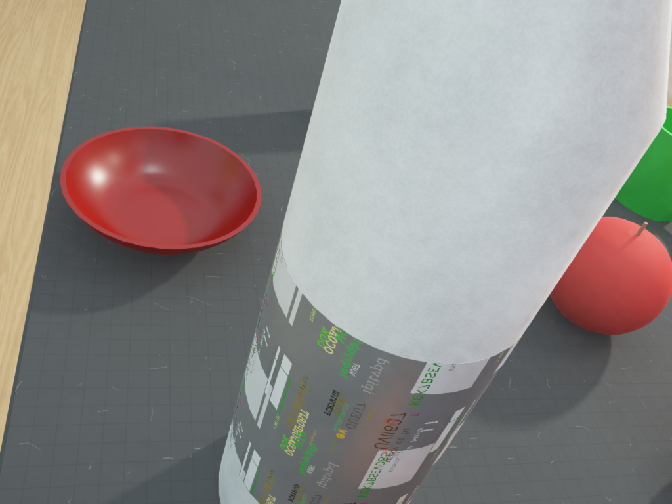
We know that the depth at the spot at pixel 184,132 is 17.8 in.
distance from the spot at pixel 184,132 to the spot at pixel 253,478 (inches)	10.5
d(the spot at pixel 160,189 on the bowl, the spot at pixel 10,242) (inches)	48.7
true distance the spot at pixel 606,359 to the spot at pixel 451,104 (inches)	13.8
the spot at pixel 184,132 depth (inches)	17.8
